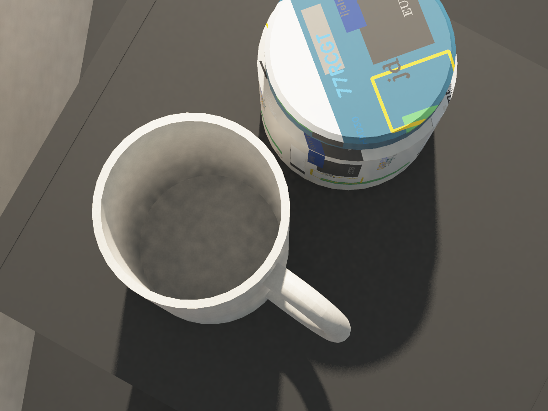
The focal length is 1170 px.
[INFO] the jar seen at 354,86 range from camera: 0.433 m
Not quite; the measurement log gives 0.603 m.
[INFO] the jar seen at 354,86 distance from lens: 0.603 m
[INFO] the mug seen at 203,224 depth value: 0.721 m
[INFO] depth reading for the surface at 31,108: 1.468 m
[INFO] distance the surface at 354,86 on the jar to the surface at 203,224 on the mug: 0.162 m
